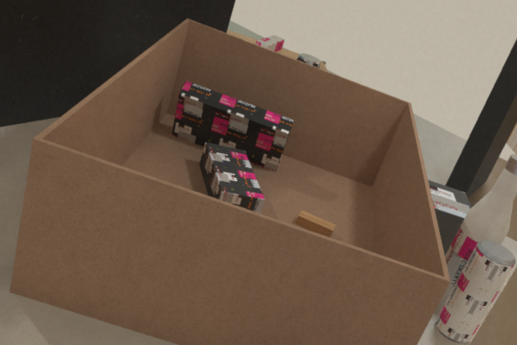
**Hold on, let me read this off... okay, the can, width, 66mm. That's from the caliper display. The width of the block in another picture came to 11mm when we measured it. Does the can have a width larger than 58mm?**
yep

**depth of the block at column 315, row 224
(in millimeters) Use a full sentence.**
Measured from the camera, the block at column 315, row 224 is 1331mm away.

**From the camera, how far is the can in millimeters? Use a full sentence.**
The range from the camera to the can is 1132mm.

